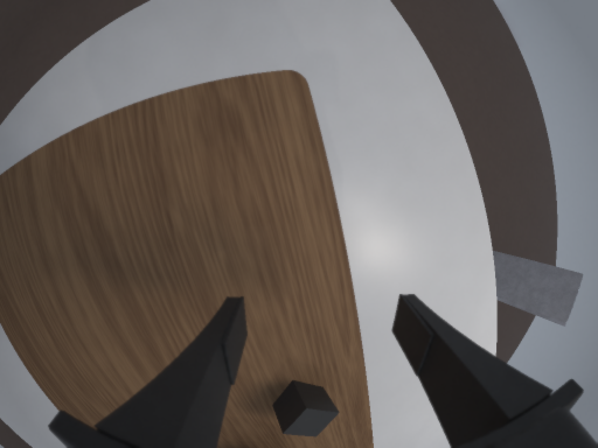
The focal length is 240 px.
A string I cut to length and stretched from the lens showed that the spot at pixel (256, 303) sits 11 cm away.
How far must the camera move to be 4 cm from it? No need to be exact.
7 cm

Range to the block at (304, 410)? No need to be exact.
About 10 cm

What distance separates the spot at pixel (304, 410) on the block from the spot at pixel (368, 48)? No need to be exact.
About 20 cm

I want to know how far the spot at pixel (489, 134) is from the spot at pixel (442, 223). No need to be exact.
About 218 cm

